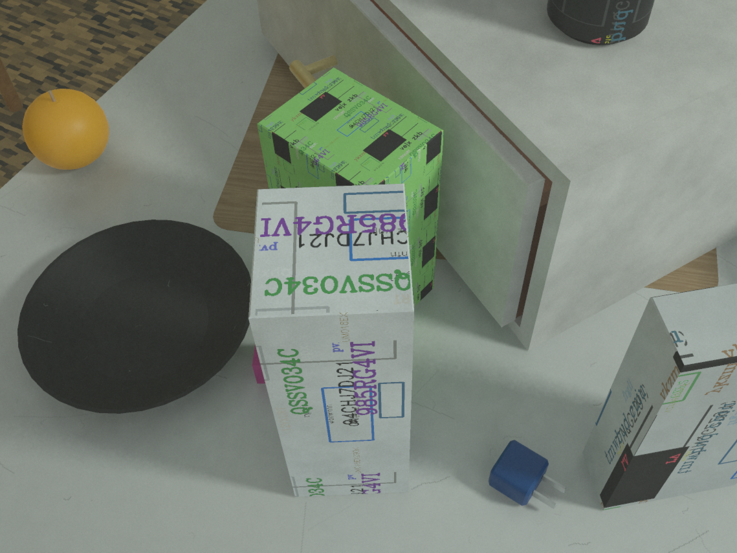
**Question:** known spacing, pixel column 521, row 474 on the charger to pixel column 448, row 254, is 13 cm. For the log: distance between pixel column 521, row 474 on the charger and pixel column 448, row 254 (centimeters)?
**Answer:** 13

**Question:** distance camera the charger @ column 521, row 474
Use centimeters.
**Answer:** 36.9

